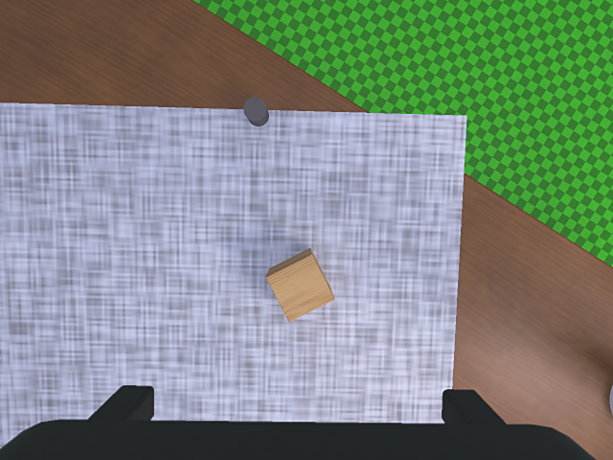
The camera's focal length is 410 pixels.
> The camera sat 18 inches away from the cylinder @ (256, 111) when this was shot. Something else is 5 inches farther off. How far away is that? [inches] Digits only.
23
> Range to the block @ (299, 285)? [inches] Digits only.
17.8
